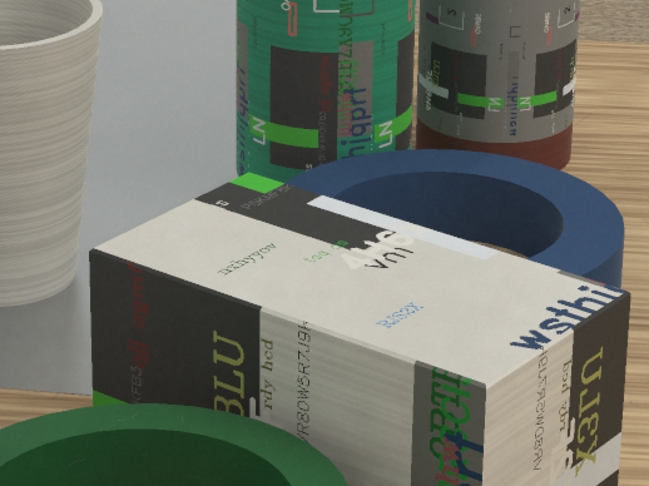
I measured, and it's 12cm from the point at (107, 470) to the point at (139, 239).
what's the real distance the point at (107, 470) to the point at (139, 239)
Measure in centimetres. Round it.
12
